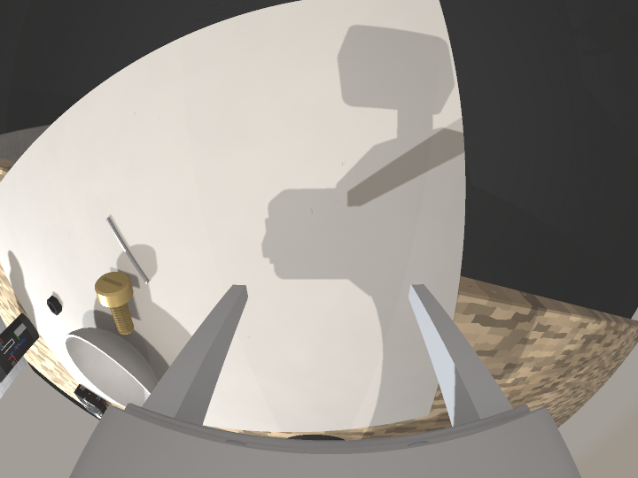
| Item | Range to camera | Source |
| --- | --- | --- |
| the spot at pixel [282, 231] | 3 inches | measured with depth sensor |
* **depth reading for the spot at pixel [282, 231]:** 3 inches
